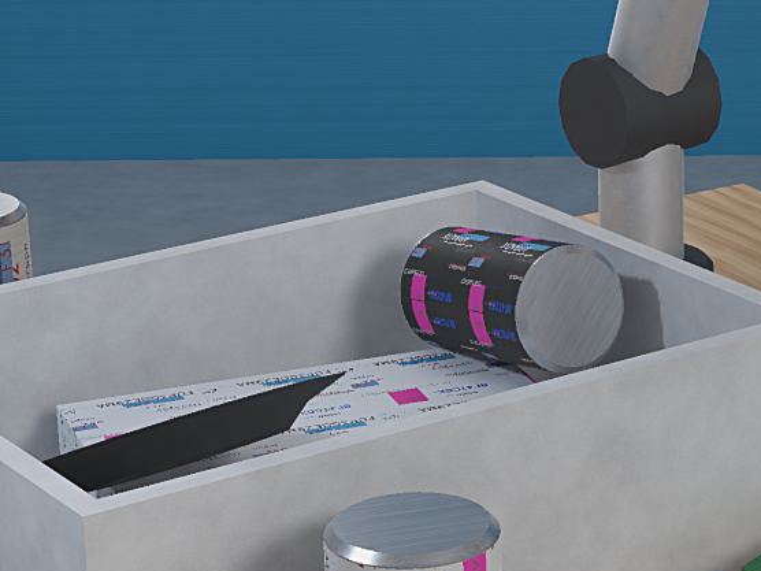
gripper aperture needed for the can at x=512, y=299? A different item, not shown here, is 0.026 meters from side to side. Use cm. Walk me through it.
Depth ≈ 151.9 cm
Edge pixels: (501, 360), (521, 236)
Apparent span = √((521 − 501)² + (360 − 236)²) = 126 px
Focal length ≈ 2970 px
Actual span = depth × apparent span / focal length = 151.9 × 126 / 2970 = 6.4 cm
